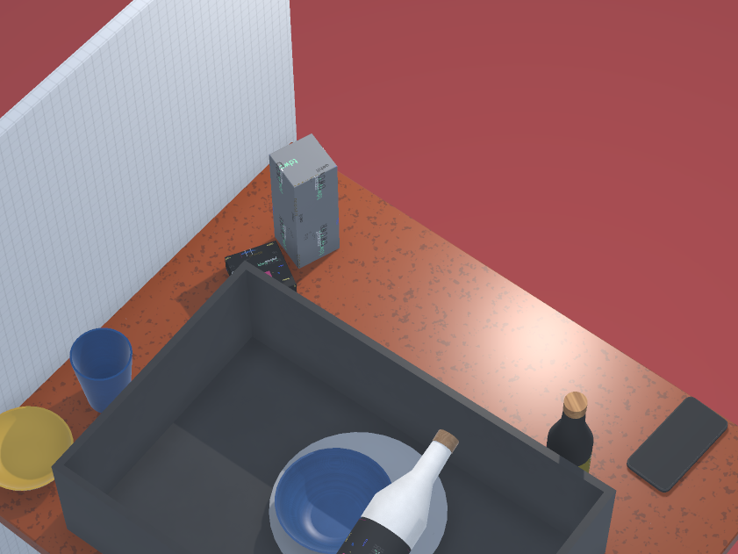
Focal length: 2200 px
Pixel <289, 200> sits 307 cm from the camera.
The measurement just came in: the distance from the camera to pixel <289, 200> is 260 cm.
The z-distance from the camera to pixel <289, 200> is 260 cm.
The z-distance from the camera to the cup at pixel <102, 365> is 259 cm.
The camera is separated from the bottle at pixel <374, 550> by 229 cm.
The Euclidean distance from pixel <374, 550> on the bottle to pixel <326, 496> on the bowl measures 22 cm.
